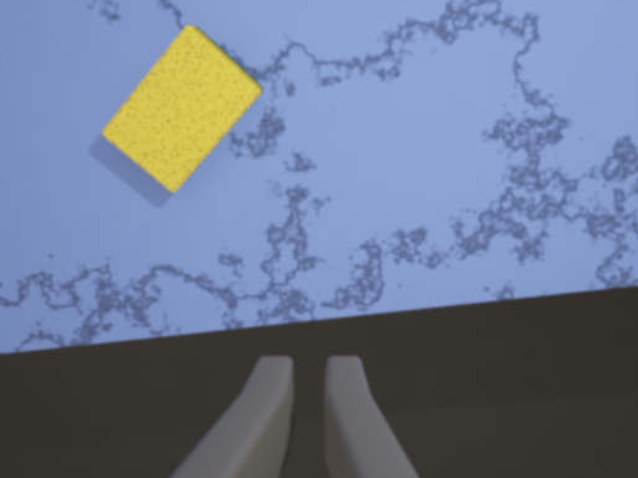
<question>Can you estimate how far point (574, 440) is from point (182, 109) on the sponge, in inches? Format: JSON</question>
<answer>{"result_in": 46.9}</answer>
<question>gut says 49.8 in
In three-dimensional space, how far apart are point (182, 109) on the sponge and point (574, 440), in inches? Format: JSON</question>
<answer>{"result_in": 46.9}</answer>
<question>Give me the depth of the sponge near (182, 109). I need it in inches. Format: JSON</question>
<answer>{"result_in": 16.9}</answer>
